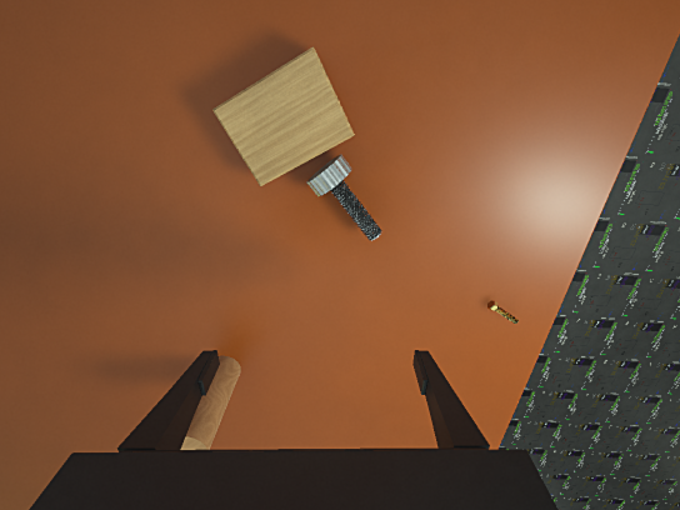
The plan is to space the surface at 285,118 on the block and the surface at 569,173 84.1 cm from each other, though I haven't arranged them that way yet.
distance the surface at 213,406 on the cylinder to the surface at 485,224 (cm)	20.8
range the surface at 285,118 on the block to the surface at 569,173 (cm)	16.1
